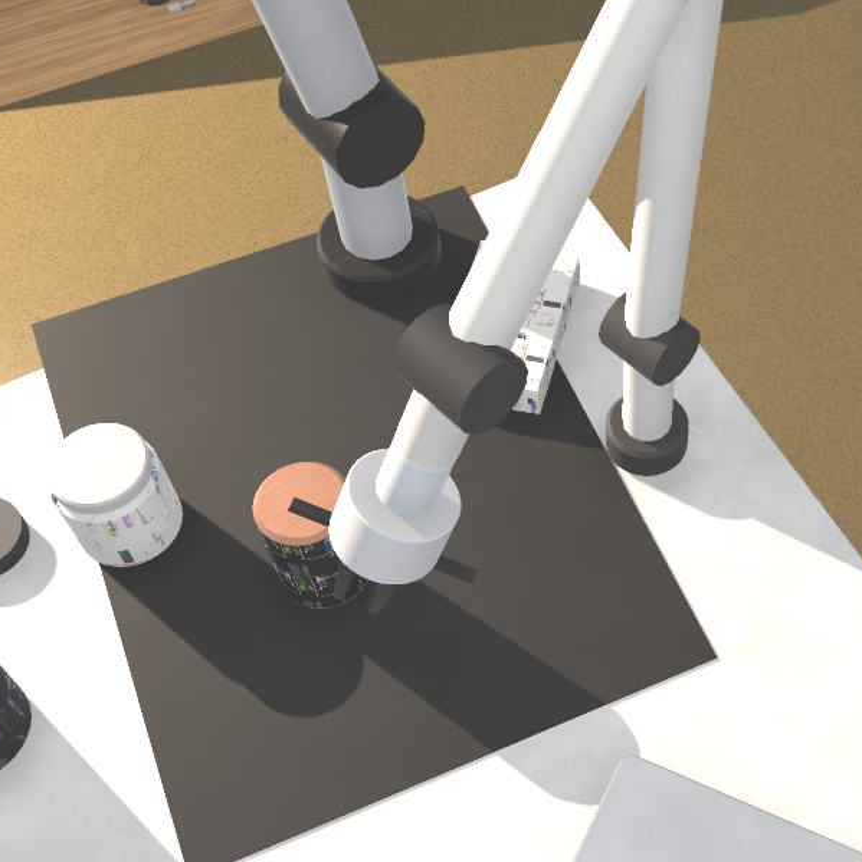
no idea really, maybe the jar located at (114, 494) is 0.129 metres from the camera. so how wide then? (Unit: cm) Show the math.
Depth ≈ 109.6 cm
Endpoints: (65, 519), (163, 470)
Size in pixels = √((163 - 65)² + (519 - 470)²) = 110 px
Focal length ≈ 1400 px
Physical size = depth · size in pixels / focal length = 109.6 · 110 / 1400 = 8.6 cm
